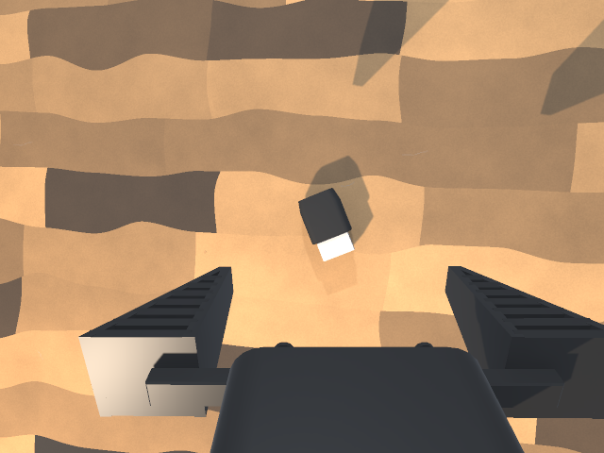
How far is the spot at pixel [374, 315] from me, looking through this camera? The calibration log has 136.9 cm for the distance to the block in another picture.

22.6 cm

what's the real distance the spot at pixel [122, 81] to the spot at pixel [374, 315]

18.9 cm

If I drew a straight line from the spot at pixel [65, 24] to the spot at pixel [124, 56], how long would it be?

4.1 cm

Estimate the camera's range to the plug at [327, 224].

21.4 cm

